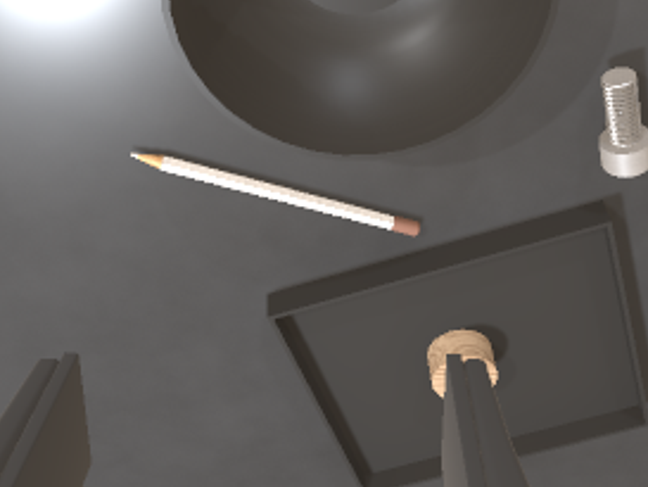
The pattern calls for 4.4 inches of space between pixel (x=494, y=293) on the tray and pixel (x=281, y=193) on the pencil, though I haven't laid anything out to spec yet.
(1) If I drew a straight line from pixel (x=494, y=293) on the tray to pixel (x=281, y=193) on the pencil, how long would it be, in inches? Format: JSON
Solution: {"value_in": 5.4}
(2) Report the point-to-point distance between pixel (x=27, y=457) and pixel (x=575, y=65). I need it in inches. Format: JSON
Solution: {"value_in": 15.2}
